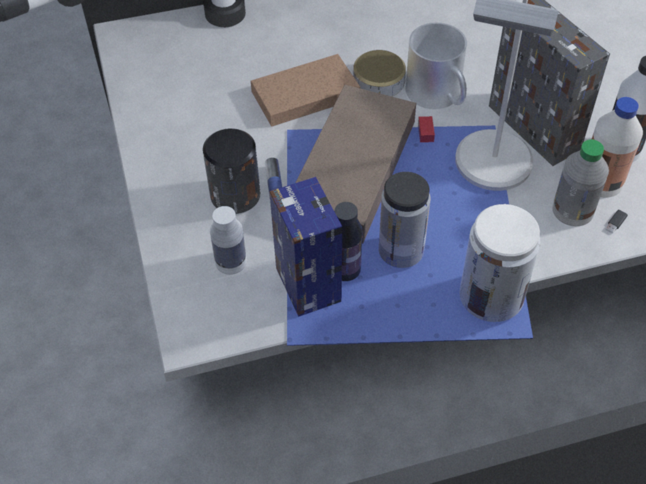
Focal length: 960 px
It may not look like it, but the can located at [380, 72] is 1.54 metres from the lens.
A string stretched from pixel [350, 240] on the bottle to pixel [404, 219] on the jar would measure 0.08 metres.
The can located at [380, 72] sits 1.54 metres from the camera.
